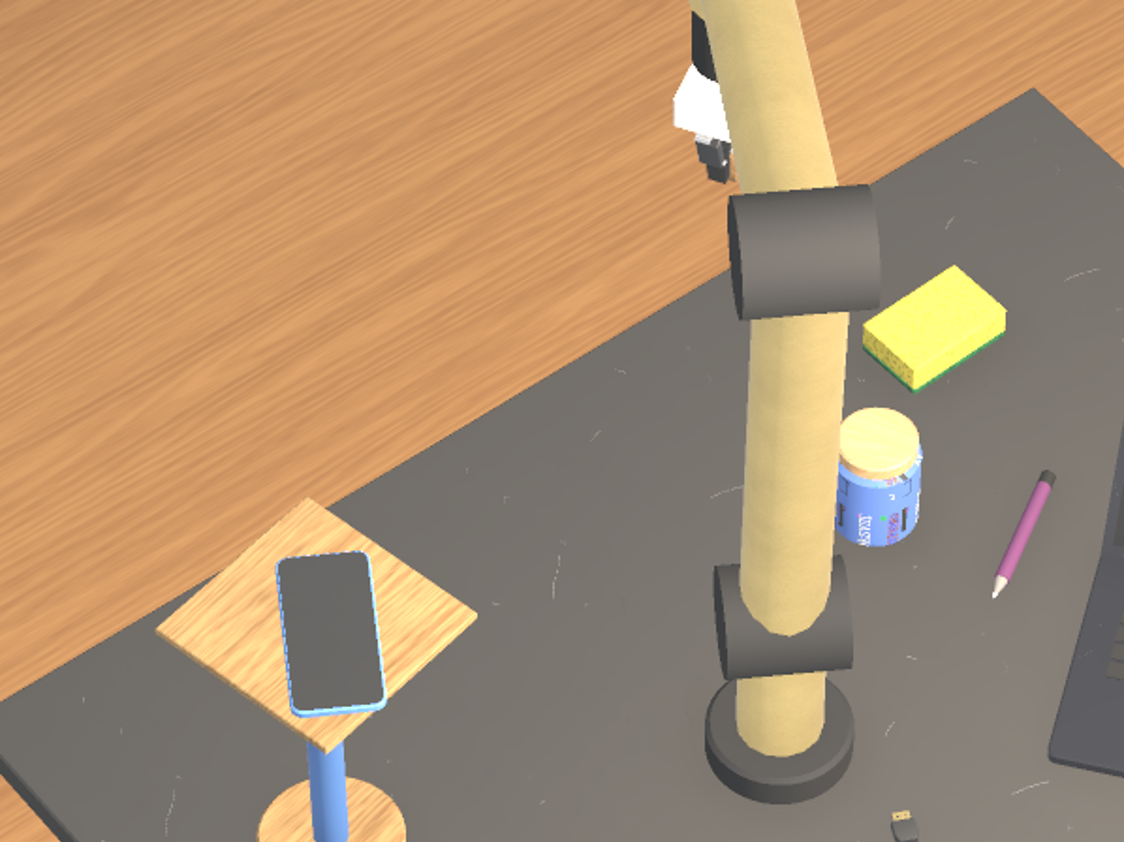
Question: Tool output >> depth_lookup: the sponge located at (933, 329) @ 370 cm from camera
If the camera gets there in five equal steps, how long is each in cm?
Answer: 74 cm

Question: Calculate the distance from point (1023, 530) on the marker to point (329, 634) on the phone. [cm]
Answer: 51 cm

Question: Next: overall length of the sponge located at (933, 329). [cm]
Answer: 8 cm

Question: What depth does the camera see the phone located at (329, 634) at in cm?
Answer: 330 cm

